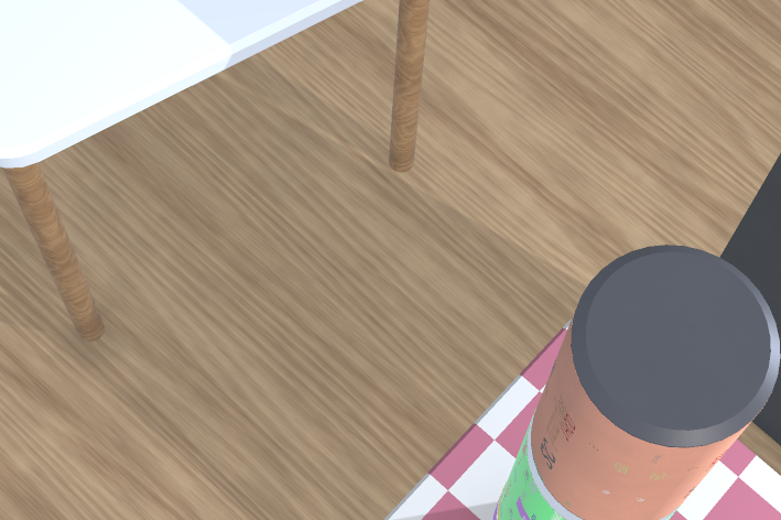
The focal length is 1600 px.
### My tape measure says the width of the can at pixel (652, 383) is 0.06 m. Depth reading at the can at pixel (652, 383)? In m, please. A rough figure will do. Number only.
0.47

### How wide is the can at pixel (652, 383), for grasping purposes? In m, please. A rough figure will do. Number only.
0.06

